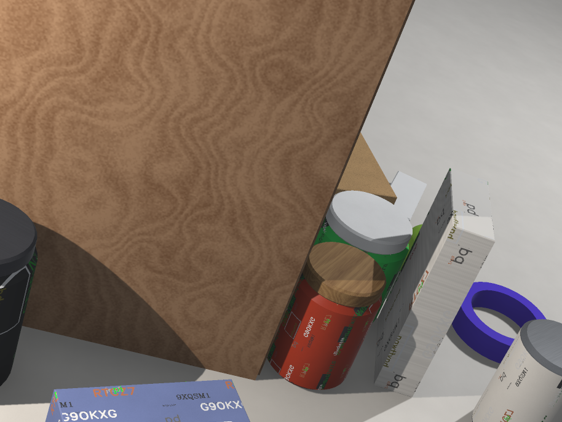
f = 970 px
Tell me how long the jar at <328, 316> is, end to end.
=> Maybe 12.6 centimeters.
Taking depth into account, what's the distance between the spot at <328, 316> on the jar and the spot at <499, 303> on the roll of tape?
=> Roughly 30.7 centimeters in a straight line.
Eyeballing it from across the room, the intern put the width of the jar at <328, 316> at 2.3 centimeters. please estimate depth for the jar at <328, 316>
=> The camera is 78 centimeters from the jar at <328, 316>.
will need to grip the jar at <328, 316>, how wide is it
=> Somewhere near 6.9 centimeters.
